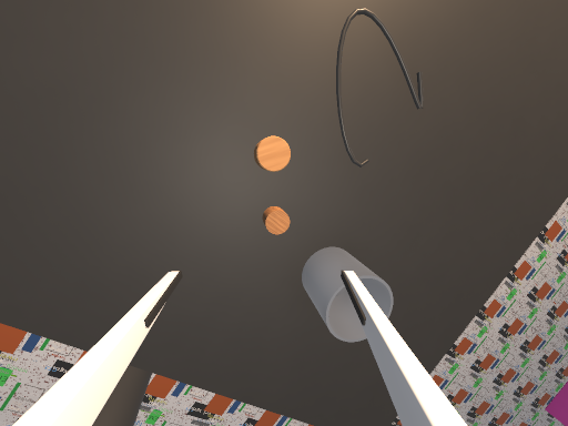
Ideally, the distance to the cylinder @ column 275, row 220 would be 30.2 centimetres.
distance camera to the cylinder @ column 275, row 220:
25.8 centimetres
